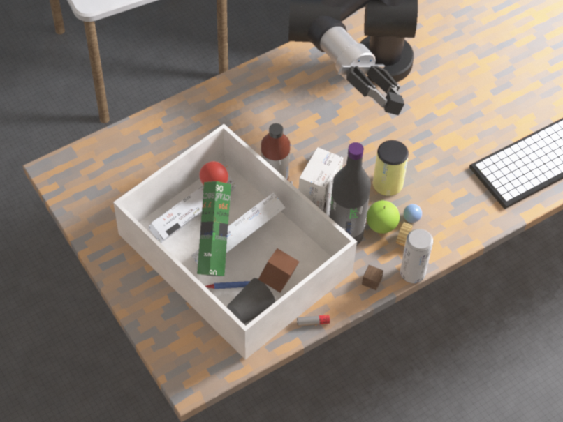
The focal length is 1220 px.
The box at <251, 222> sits 8 feet from the camera.
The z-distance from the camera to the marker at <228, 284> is 8 feet.
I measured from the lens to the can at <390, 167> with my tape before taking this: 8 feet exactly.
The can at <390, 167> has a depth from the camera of 8 feet.
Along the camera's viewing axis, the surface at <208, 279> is 8 feet out.
